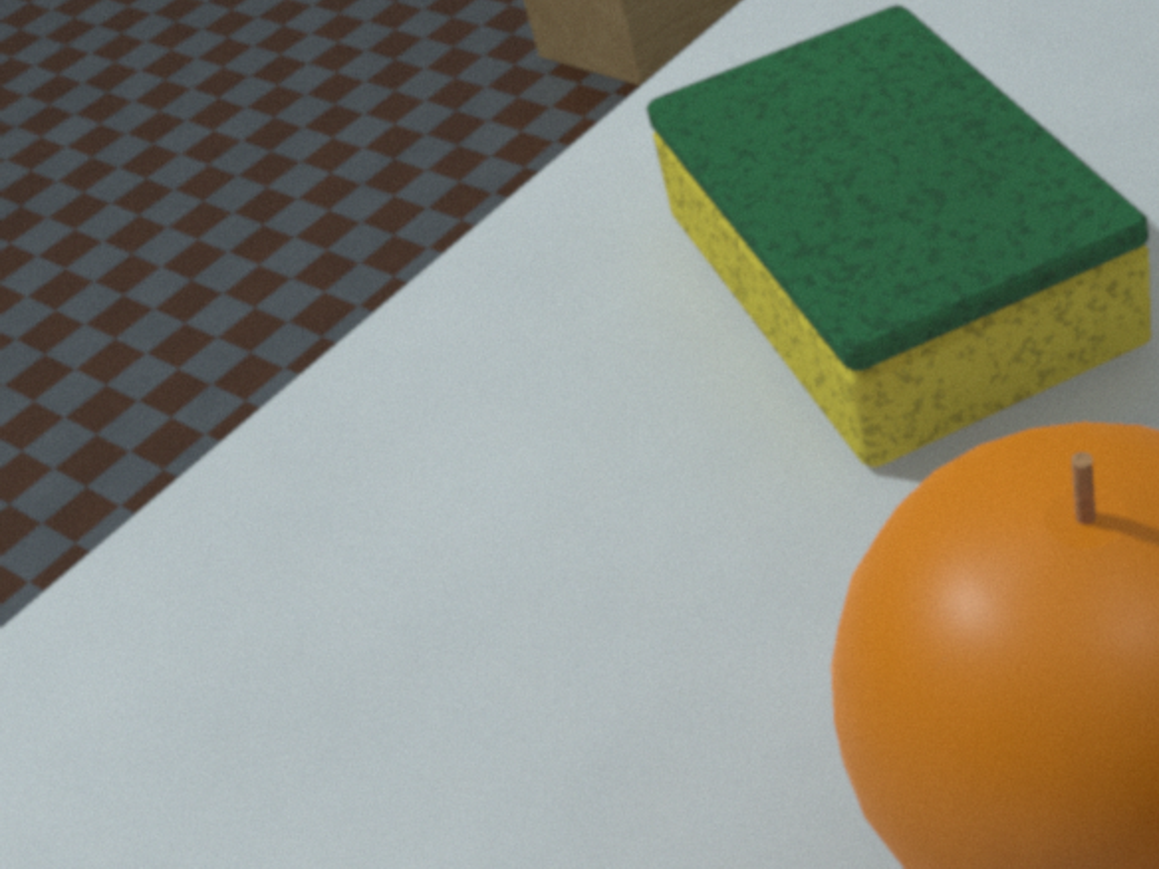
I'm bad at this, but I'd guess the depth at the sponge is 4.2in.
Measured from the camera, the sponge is 12.9in away.
